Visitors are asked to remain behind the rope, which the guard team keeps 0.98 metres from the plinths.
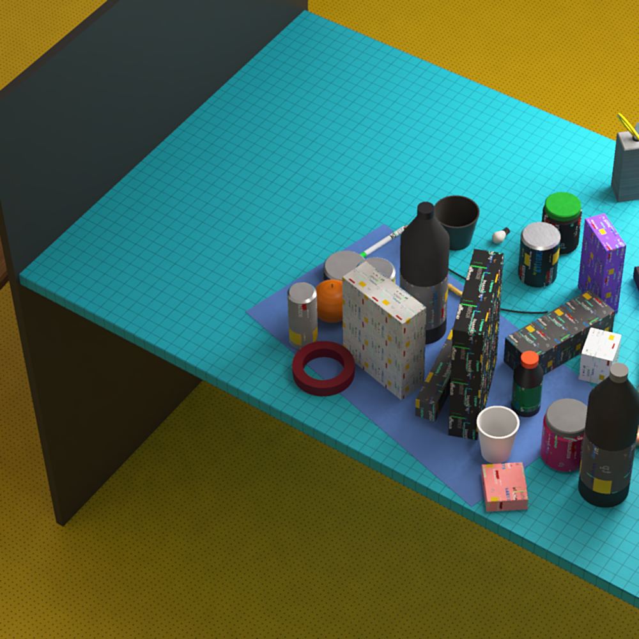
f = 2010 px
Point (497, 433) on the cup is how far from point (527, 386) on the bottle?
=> around 0.1 metres
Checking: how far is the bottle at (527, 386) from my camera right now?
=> around 3.53 metres
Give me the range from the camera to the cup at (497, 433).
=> around 3.54 metres
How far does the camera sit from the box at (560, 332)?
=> around 3.64 metres
